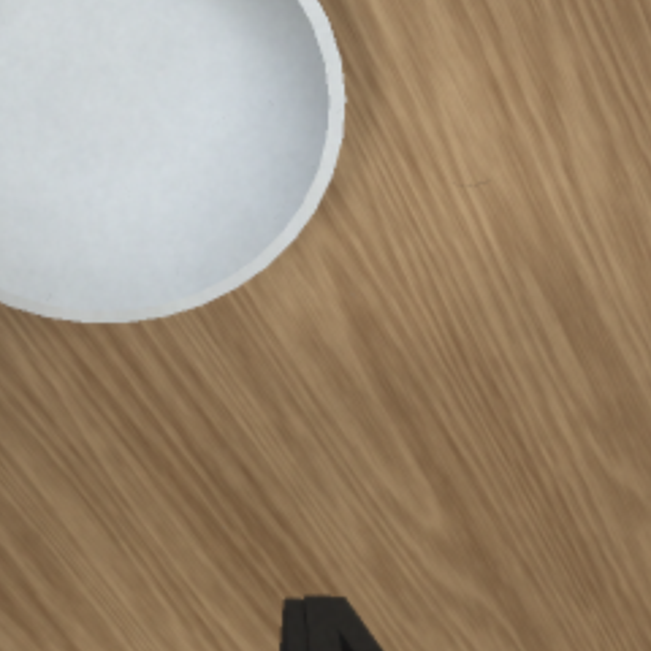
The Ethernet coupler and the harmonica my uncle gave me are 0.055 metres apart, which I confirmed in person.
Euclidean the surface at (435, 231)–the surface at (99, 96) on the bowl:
0.084 metres
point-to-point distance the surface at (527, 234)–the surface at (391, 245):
0.031 metres
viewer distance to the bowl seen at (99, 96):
0.238 metres
